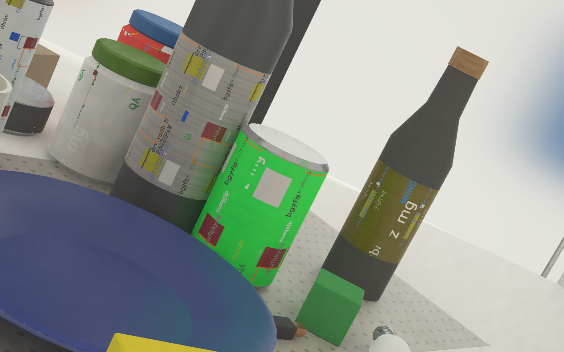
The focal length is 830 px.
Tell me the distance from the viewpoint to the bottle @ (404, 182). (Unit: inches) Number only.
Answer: 27.6
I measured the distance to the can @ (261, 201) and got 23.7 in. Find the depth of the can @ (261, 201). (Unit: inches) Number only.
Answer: 23.7
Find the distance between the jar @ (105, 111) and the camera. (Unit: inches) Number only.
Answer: 26.1
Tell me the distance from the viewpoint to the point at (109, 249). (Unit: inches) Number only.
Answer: 22.4
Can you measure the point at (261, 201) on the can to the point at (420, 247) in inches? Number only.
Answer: 17.4
